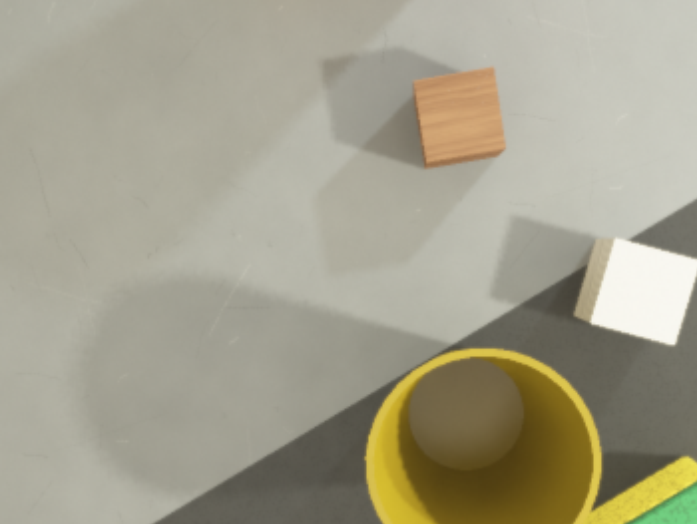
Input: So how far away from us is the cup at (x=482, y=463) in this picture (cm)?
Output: 40.5 centimeters
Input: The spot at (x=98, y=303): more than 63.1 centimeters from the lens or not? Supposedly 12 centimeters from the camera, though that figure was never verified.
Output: no
